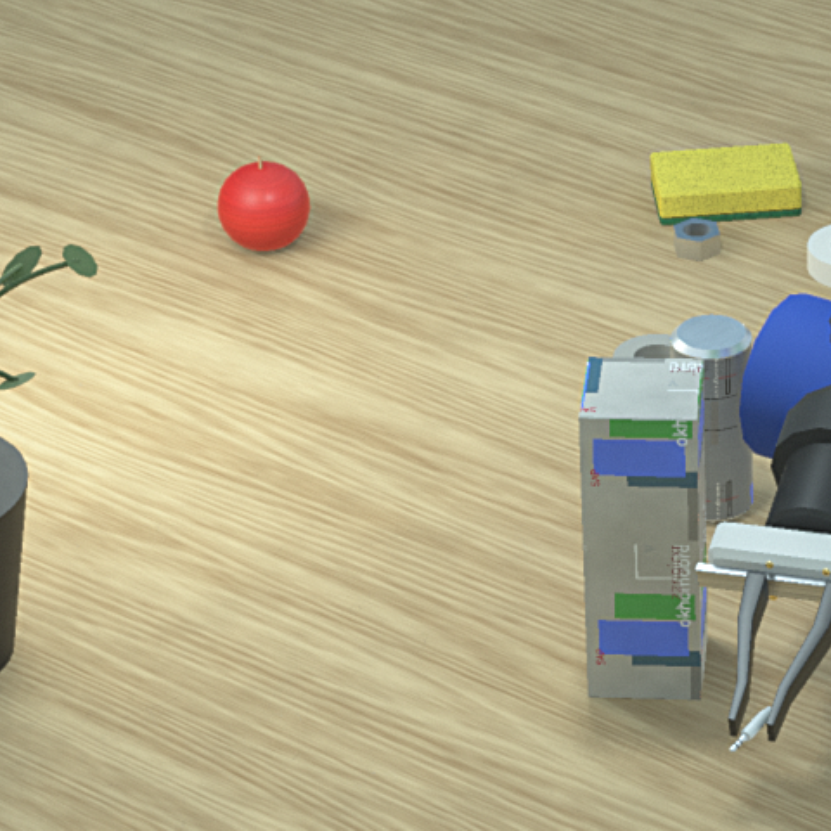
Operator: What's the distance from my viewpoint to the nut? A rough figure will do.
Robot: 297cm
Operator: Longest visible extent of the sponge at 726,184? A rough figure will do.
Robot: 11cm
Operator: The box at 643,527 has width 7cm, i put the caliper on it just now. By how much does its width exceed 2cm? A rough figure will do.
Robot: 5cm
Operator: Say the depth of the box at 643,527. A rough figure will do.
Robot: 230cm
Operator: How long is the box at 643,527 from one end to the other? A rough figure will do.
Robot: 20cm
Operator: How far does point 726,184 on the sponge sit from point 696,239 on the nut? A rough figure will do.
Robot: 7cm
